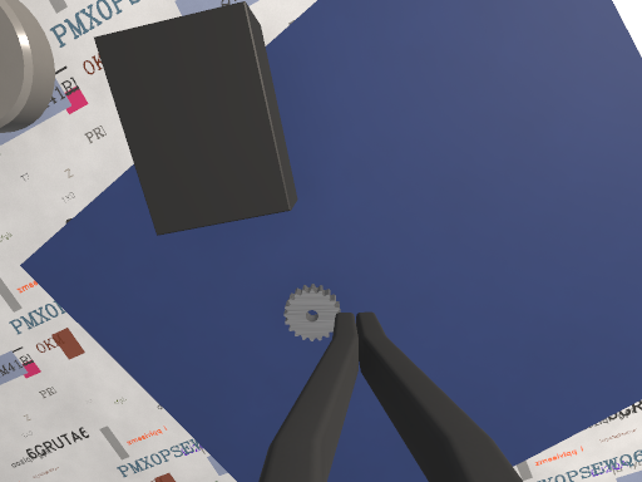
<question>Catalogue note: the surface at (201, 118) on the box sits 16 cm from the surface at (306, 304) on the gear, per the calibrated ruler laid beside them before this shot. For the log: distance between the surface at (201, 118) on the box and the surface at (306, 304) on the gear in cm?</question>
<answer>16 cm</answer>
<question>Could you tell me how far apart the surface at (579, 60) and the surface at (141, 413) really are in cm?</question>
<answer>around 46.9 cm</answer>
